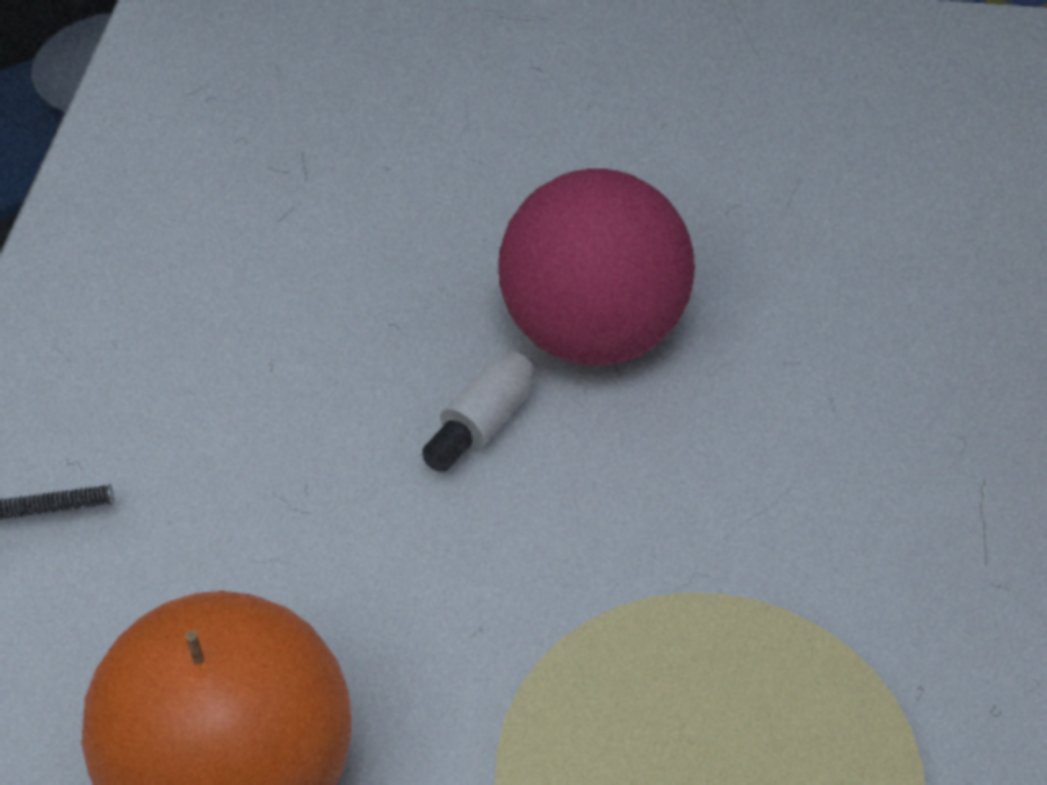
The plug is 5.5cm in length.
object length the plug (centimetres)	5.5
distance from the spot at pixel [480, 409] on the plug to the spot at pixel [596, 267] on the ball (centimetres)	6.6
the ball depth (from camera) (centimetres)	58.4
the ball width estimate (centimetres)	7
